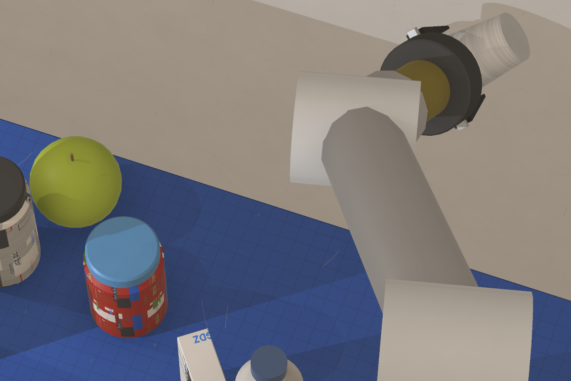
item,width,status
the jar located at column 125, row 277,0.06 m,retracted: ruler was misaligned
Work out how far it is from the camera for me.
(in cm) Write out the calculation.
Real size ~ 6.9 cm
Edges: (86, 283), (165, 271)
Apparent size = sqrt((165 - 86)**2 + (283 - 271)**2) = 80 px
Focal length ~ 2350 px
Depth = focal length * real size / apparent size = 2350 * 6.9 / 80 = 202.7 cm
